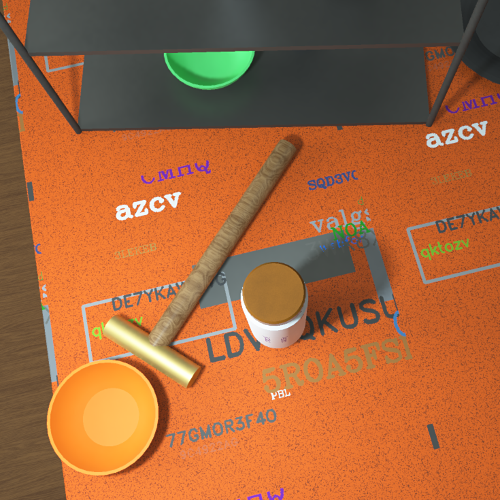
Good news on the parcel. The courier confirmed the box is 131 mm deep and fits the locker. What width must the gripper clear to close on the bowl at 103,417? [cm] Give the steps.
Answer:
Distance ≈ 61.4 cm
Edges: (47, 417), (158, 417)
Apparent span = 158 − 47 = 111 px
Focal length ≈ 600 px
Physical span = distance × apparent span / focal length = 61.4 × 111 / 600 = 11.4 cm
